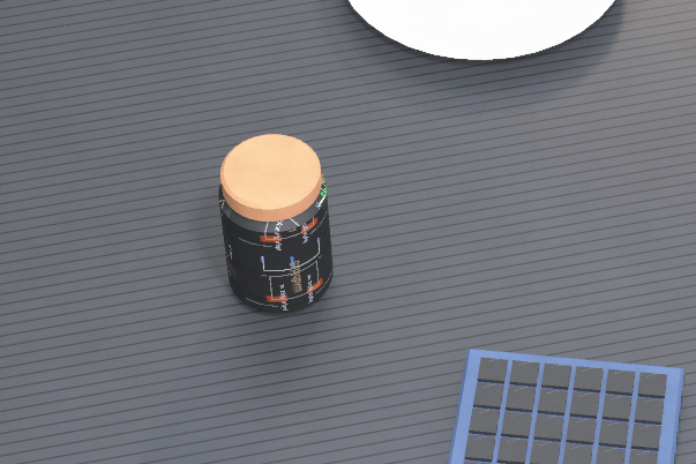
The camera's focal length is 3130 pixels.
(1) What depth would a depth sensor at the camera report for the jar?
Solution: The camera is 1.84 m from the jar.
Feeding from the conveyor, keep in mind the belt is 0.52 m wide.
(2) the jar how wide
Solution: Close to 0.06 m.
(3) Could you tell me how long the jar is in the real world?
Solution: Estimated 0.11 m.
